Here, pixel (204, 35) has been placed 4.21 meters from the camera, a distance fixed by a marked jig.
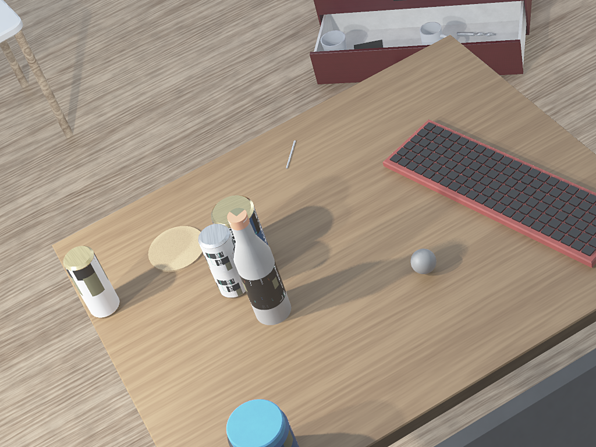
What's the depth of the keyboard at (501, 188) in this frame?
2.03 meters
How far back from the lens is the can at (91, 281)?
1.98 meters
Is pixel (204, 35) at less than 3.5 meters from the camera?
nope
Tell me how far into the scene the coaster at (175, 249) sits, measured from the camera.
2.13 meters
